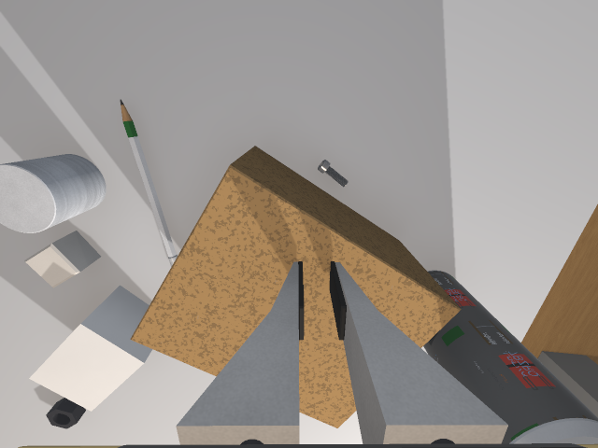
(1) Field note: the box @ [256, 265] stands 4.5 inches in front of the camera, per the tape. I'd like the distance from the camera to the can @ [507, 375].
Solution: 4.8 inches.
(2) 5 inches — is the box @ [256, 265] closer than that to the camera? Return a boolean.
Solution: True
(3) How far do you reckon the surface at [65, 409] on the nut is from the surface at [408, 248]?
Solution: 12.4 inches.
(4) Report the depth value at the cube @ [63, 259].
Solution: 6.7 inches.
